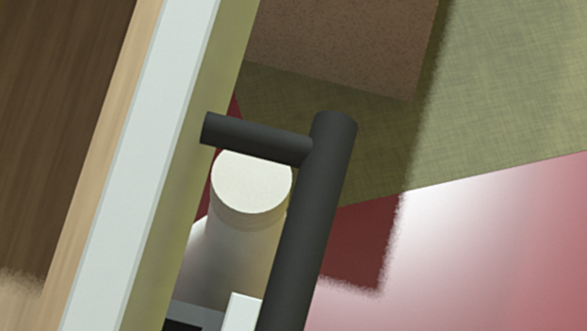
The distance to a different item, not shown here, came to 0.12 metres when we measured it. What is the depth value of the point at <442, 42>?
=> Roughly 1.12 metres.
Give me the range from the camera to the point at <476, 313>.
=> The camera is 1.05 metres from the point at <476, 313>.
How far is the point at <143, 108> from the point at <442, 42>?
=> Somewhere around 0.66 metres.
